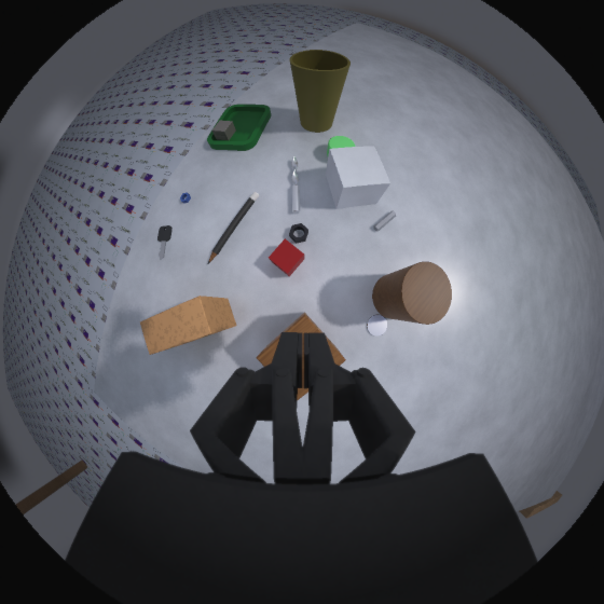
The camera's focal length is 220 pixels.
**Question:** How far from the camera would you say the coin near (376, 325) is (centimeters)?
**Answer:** 23.7 cm

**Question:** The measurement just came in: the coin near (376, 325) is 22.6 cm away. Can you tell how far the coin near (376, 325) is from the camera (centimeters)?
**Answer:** 22.6 cm

